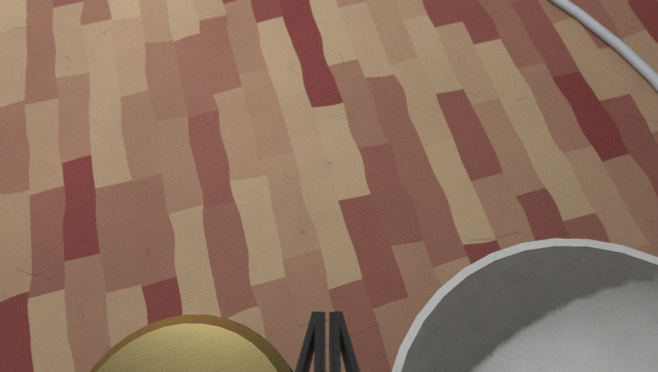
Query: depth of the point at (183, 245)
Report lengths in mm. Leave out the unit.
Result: 236
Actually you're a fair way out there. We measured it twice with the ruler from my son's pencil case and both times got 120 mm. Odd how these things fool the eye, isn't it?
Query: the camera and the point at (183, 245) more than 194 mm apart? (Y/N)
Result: N
